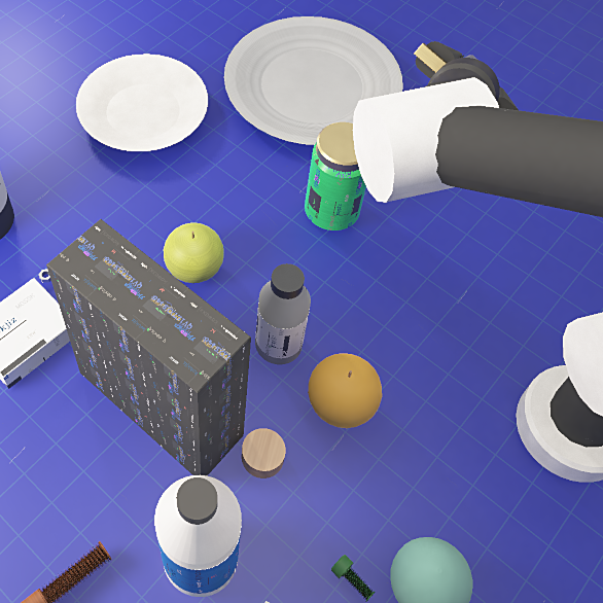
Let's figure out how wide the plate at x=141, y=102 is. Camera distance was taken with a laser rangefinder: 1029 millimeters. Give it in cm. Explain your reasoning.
Depth = 102.9 cm (as stated)
Opposite edges: (76, 102), (207, 102)
Apparent size = 207 − 76 = 131 px
Focal length ≈ 830 px
Actual size = depth × apparent size / focal length = 102.9 × 131 / 830 = 16.2 cm
